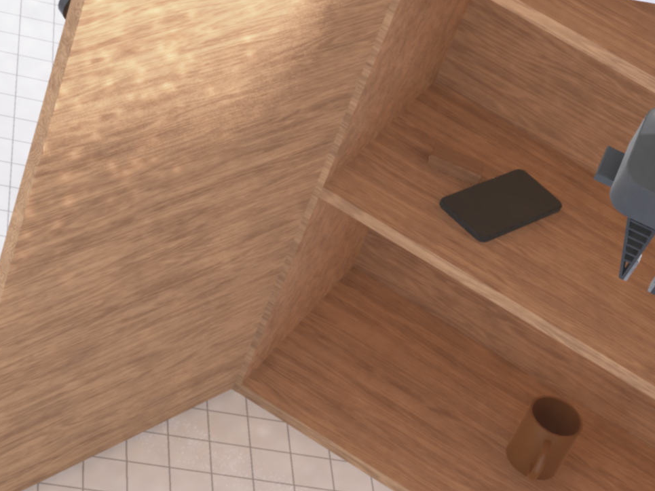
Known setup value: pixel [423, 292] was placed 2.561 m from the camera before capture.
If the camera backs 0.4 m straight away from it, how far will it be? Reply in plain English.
It works out to 2.961 m.
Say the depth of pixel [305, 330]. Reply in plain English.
Depth: 2.454 m.
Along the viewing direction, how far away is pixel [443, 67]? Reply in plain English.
It's 2.371 m away.
